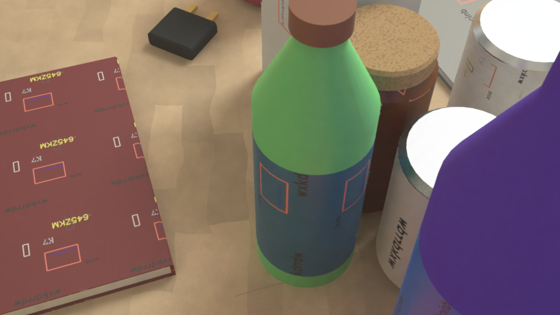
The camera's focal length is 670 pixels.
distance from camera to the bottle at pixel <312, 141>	12.5 inches
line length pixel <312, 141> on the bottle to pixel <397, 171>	2.8 inches
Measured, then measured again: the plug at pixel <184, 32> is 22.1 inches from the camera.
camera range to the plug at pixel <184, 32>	22.1 inches
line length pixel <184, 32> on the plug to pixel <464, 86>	9.5 inches
